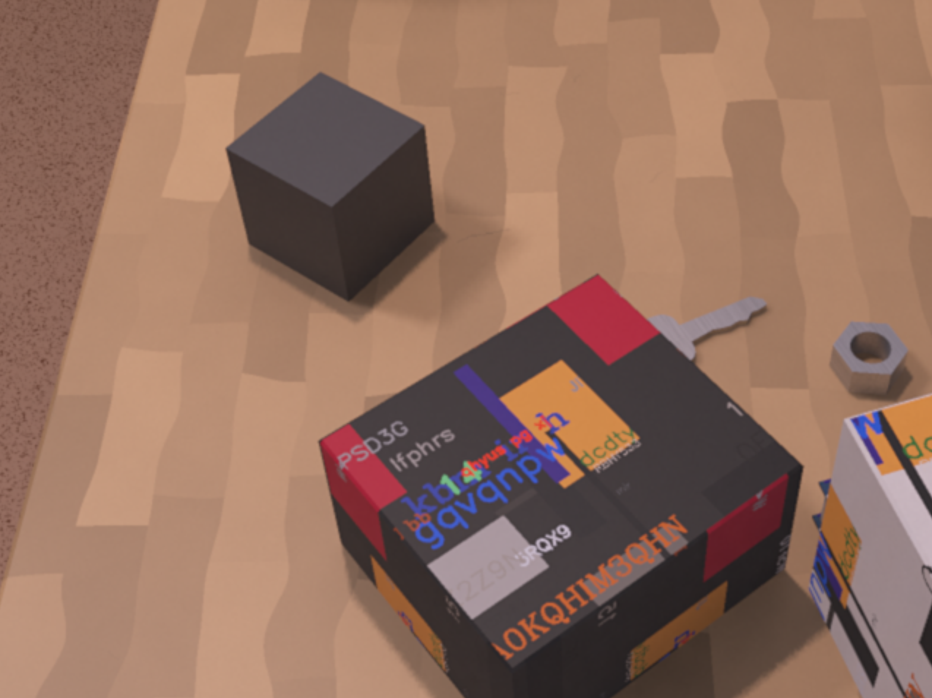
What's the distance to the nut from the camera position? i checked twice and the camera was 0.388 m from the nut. 0.388 m
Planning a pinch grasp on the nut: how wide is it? 0.018 m
